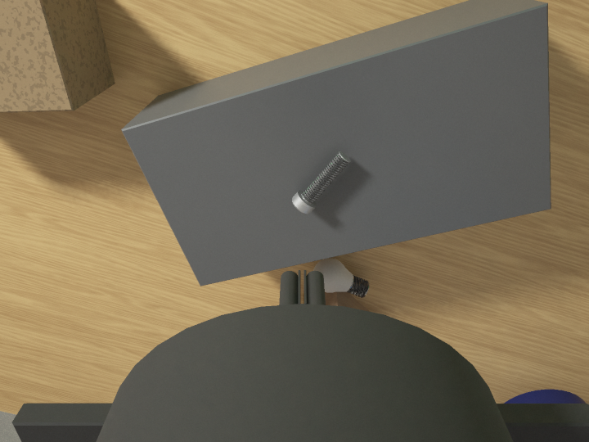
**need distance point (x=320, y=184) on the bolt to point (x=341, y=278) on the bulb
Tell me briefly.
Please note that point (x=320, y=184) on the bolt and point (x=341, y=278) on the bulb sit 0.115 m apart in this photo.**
Straight line: 0.115 m.

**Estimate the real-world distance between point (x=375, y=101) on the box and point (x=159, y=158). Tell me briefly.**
I get 0.112 m.

